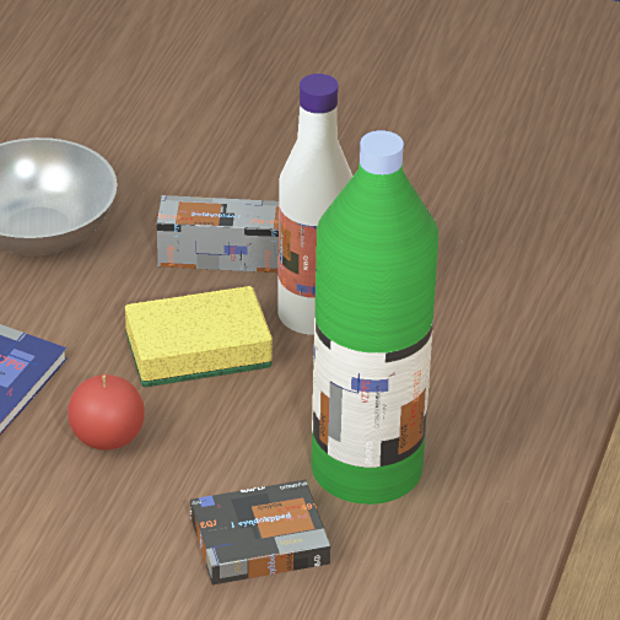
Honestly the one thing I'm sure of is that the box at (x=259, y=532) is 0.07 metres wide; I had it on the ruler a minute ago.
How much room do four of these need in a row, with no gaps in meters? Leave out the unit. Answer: 0.28
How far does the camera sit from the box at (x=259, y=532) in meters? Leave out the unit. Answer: 1.33
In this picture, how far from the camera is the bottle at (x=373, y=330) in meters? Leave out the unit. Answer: 1.28
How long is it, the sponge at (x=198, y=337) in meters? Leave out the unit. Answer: 0.08
